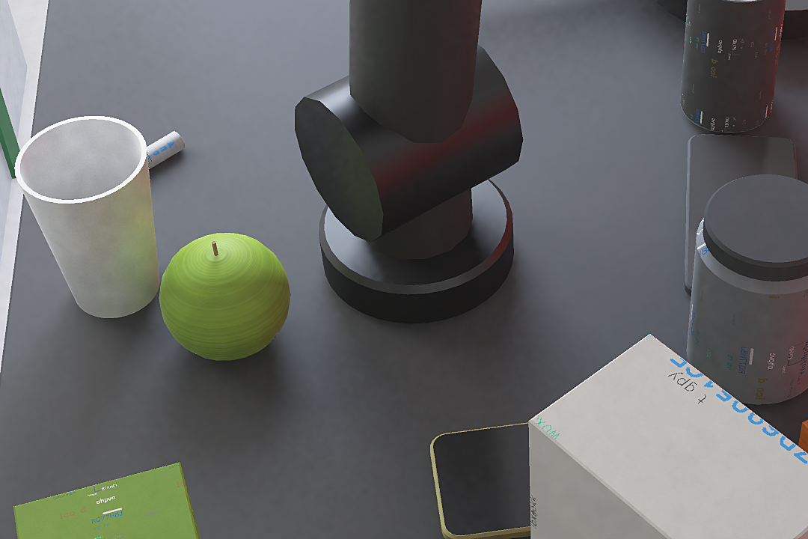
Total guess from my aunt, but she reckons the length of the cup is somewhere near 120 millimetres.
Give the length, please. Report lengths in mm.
128 millimetres
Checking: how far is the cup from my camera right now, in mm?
972 millimetres
